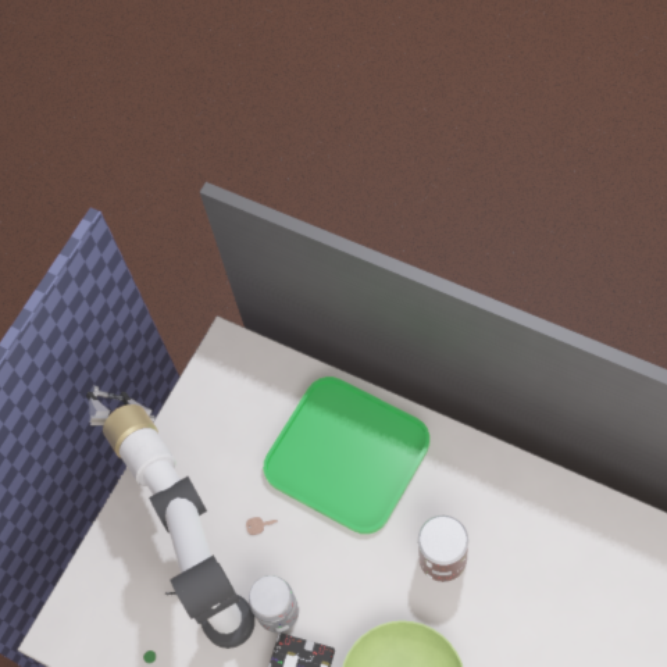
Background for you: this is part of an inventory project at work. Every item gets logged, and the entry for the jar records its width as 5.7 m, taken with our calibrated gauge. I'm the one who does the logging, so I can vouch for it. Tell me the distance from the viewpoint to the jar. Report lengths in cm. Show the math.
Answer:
5.7 m can't be right, so I'll go by the picture.
Physical size ≈ 6.3 cm
Edge pixels: (253, 614), (293, 594)
Size in the image = √((293 − 253)² + (614 − 594)²) = 45 px
Focal length ≈ 1240 px
Distance = focal length × physical size / size in the image = 1240 × 6.3 / 45 = 173.6 cm
